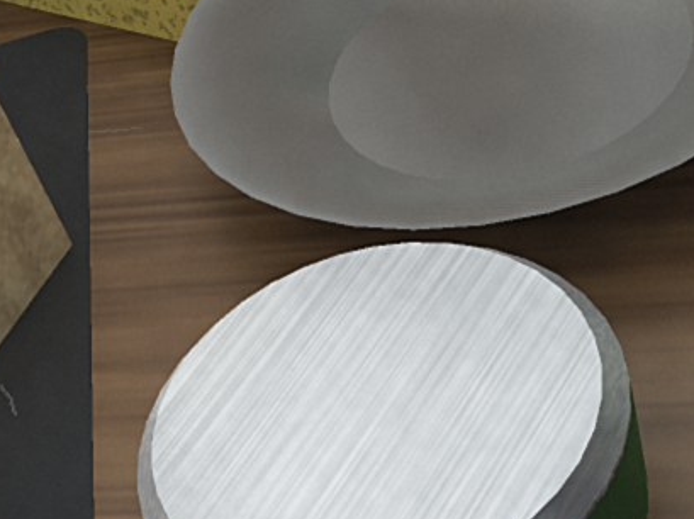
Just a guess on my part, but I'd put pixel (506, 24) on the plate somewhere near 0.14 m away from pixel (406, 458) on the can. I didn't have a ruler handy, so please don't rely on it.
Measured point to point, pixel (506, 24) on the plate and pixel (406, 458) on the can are 0.164 m apart.
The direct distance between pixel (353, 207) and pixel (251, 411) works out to 0.071 m.
